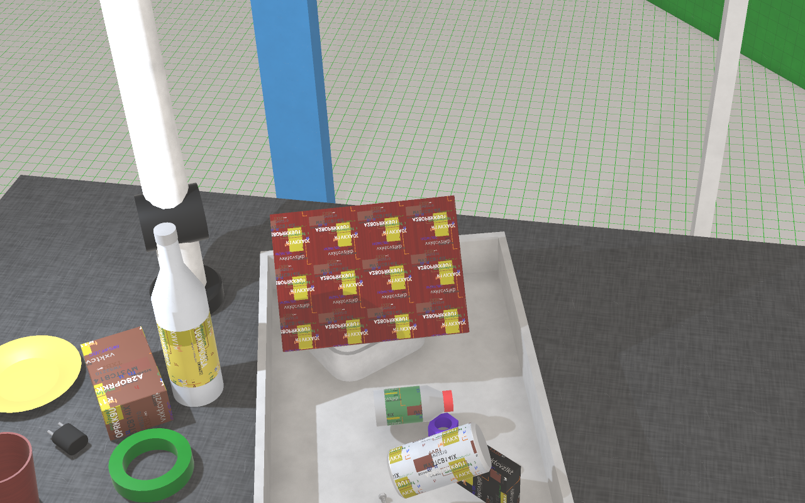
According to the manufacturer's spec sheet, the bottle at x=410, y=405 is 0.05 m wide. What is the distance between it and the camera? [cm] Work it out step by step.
Actual size = 5.0 cm, as given
Edges: (412, 386), (415, 422)
Size in the image = √((415 − 412)² + (422 − 386)²) = 36 px
Focal length ≈ 1130 px
Depth = focal length × actual size / size in the image = 1130 × 5.0 / 36 = 156.9 cm
